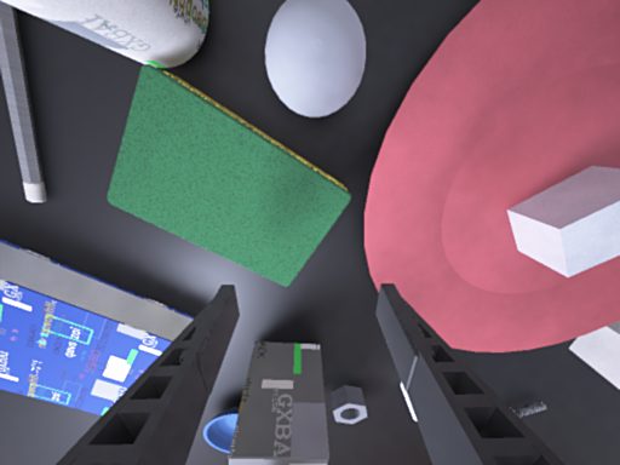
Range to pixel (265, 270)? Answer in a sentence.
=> The depth is 5.4 inches.
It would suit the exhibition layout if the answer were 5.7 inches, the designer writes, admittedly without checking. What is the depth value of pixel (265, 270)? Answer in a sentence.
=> It's about 5.4 inches away.
